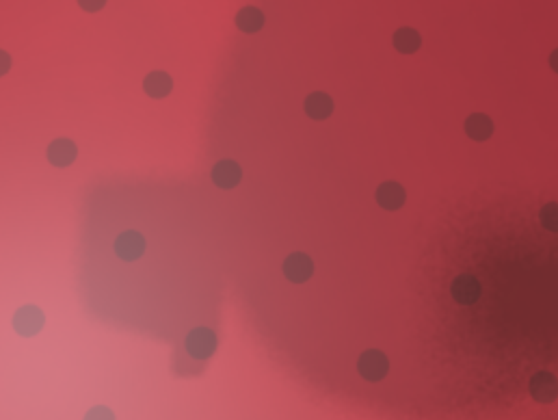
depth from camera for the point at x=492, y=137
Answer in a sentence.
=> Its depth is about 177 mm.
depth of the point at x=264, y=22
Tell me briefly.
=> Depth: 181 mm.
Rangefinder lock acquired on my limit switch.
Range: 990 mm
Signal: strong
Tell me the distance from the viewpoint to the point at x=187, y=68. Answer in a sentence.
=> It's 179 mm away.
